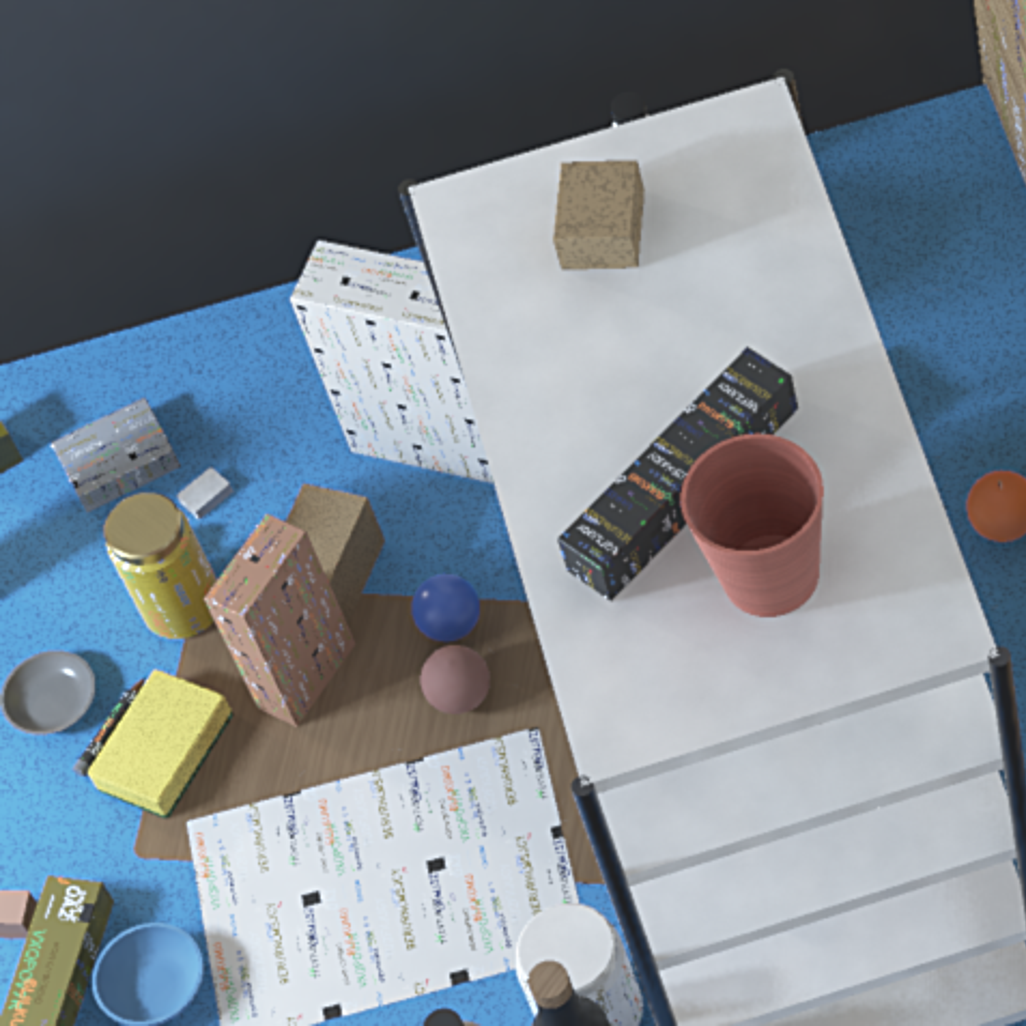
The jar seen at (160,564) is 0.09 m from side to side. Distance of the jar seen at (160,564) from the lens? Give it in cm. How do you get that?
Physical span = 9.0 cm (given)
Edges: (124, 584), (200, 546)
Apparent span = √((200 − 124)² + (584 − 546)²) = 85 px
Focal length ≈ 3600 px
Depth = focal length × physical span / apparent span = 3600 × 9.0 / 85 = 381.2 cm
